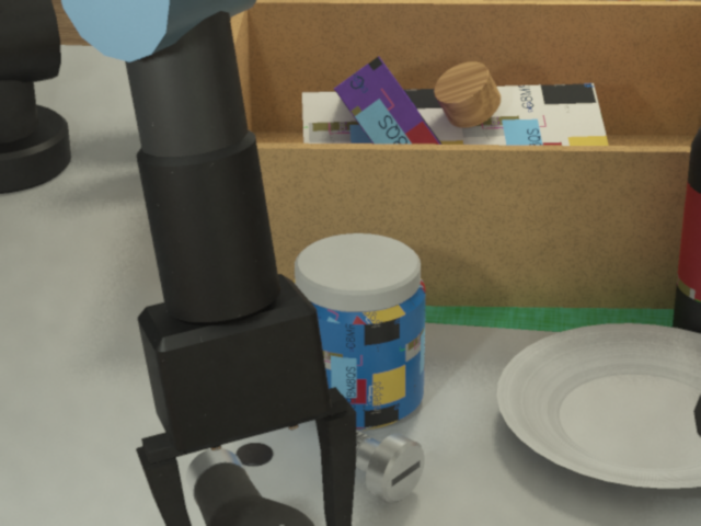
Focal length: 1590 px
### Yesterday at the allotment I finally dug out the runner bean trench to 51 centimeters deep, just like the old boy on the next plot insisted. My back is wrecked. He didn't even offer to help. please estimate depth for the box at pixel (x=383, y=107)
111.7 centimeters.

